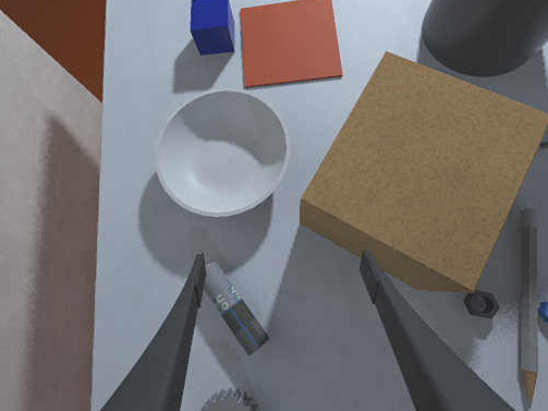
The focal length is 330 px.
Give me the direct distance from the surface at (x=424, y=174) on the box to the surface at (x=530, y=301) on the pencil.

approximately 12.4 cm

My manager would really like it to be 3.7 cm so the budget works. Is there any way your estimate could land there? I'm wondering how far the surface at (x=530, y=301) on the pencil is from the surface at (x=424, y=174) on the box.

approximately 12.4 cm

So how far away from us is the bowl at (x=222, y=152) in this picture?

approximately 26.7 cm

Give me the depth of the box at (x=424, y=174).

approximately 17.7 cm

